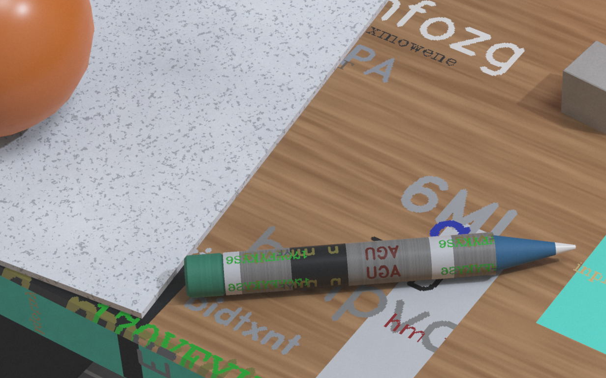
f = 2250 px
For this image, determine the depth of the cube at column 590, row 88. 33 in
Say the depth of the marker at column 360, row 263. 31 in
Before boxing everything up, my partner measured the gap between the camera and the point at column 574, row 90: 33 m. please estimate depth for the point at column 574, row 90 33 m can't be right. It looks like about 33.2 in.
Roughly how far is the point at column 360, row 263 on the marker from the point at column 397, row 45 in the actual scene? 5.2 in
